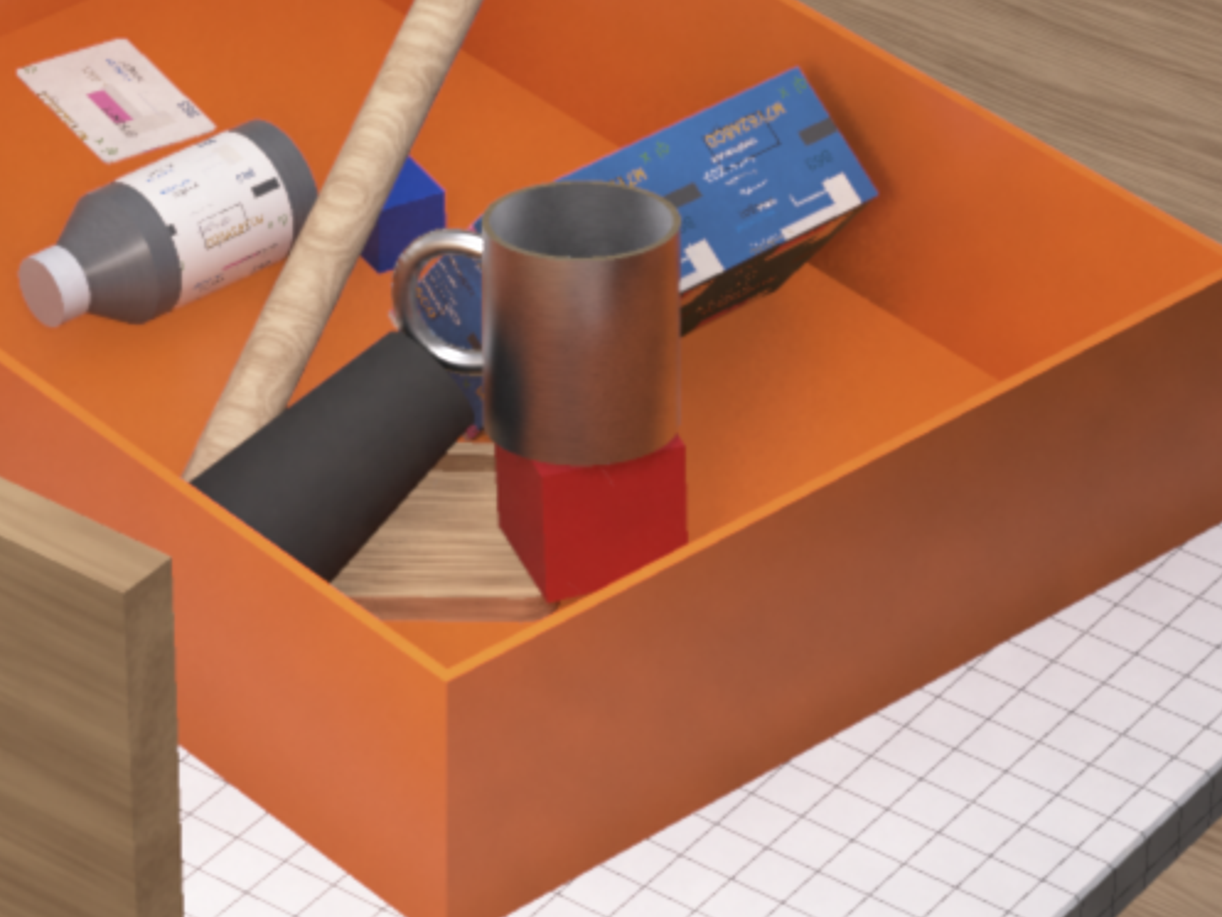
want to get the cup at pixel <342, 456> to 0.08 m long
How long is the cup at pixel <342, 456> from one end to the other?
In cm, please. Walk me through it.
Depth ≈ 226.9 cm
Edge pixels: (258, 532), (432, 359)
Span in pixels = sqrt((432 - 258)^2 + (532 - 359)^2) = 245 px
Focal length ≈ 6130 px
True span = depth * span in pixels / focal length = 226.9 * 245 / 6130 = 9.1 cm
